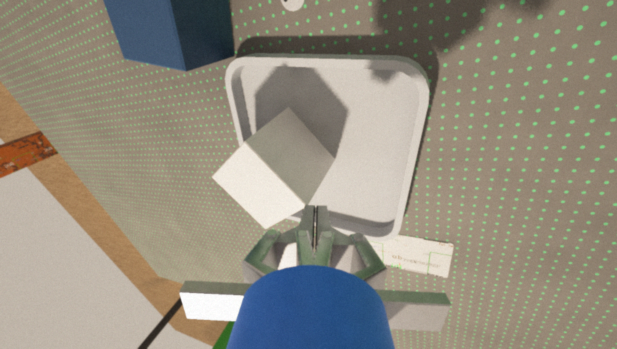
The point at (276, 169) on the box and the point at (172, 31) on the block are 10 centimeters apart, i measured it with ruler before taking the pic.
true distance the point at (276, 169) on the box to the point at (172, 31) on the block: 10 centimeters
